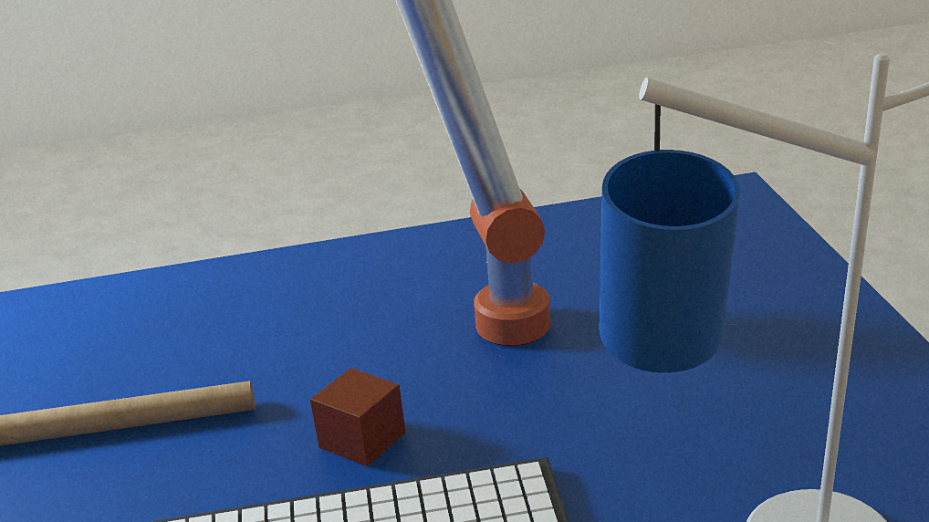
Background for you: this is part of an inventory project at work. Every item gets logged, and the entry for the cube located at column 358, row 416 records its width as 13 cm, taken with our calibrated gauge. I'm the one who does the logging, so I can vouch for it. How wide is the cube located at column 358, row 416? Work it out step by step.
Actual size = 13.0 cm, as given
There's nothing to calculate: the width is 13.0 cm.
